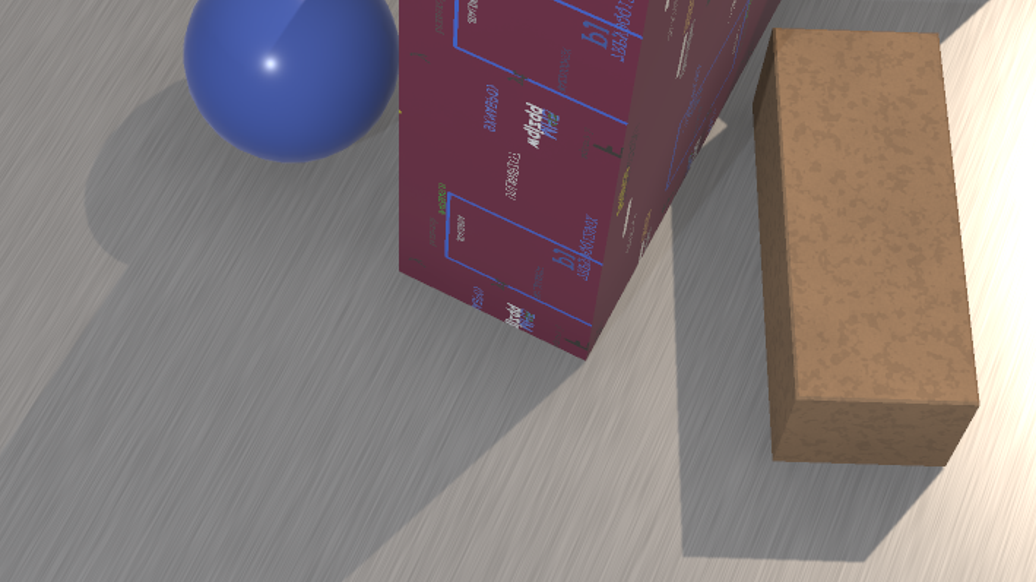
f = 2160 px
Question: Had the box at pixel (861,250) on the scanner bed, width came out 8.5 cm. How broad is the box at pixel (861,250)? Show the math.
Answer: Actual size ≈ 8.5 cm (your figure)
There's nothing to calculate: the width is 8.5 cm.
